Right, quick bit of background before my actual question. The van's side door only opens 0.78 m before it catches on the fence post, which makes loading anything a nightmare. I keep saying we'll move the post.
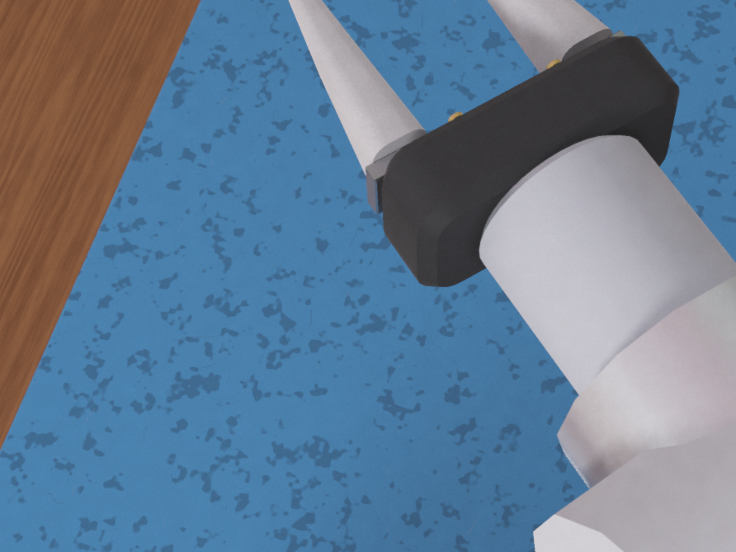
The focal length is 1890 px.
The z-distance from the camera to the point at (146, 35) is 1.846 m.
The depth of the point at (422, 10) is 0.975 m.
